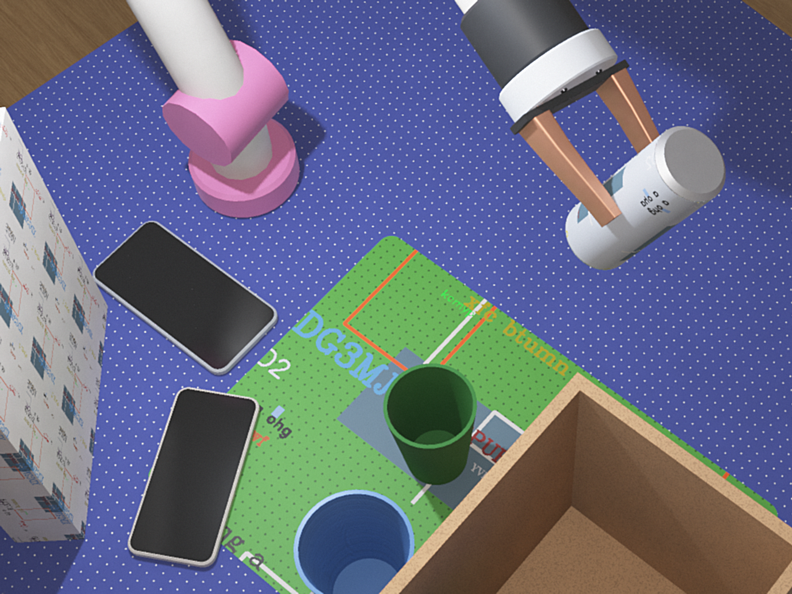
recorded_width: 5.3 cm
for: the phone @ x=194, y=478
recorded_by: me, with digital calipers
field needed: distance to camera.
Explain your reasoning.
True size = 5.3 cm (as stated)
Opposite edges: (153, 464), (236, 489)
Apparent size = sqrt((236 - 153)^2 + (489 - 464)^2) = 87 px
Focal length ≈ 1460 px
Distance = focal length * true size / apparent size = 1460 * 5.3 / 87 = 88.9 cm
